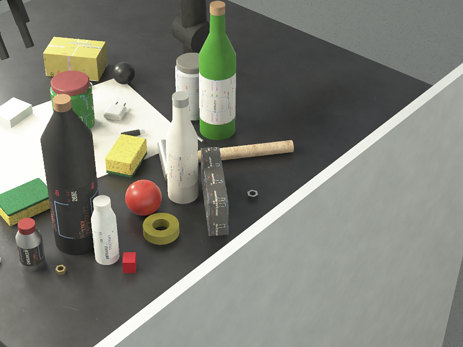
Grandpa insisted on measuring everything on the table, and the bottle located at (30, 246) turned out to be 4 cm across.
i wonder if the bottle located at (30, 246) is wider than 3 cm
yep
